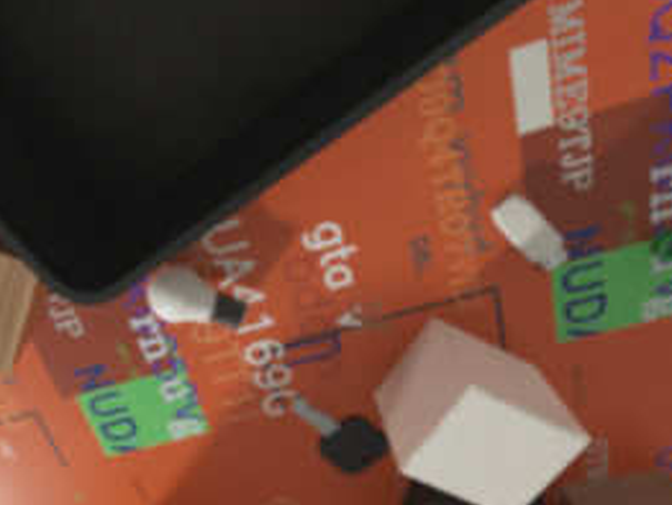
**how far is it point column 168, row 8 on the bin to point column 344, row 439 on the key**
Around 16.9 cm

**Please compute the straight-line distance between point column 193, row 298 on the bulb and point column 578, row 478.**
Around 18.4 cm

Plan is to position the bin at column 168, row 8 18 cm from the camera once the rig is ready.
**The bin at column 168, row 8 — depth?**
Around 18.8 cm

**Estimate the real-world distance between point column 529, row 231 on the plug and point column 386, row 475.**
Around 11.6 cm

